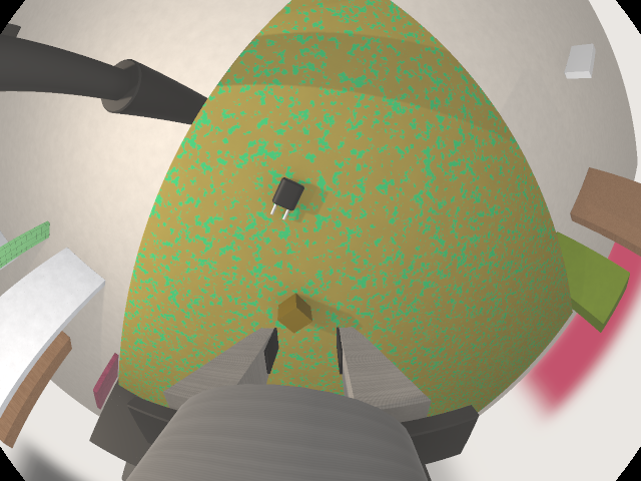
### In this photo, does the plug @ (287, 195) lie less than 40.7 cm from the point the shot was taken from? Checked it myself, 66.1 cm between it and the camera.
No

